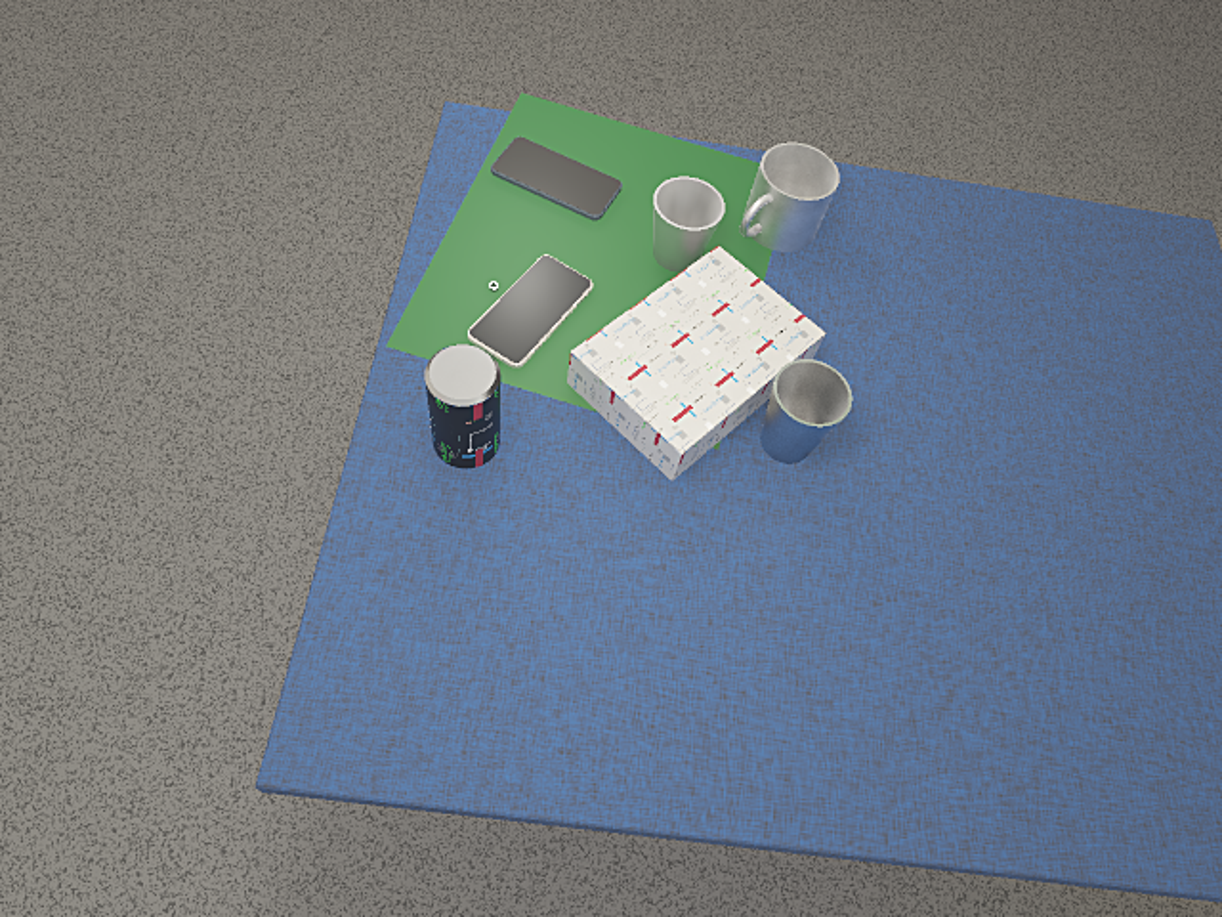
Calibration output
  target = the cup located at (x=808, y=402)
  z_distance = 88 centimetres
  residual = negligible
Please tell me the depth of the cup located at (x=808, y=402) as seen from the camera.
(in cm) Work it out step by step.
Distance from the camera = 88.0 cm, as given
Answer: 88.0 cm
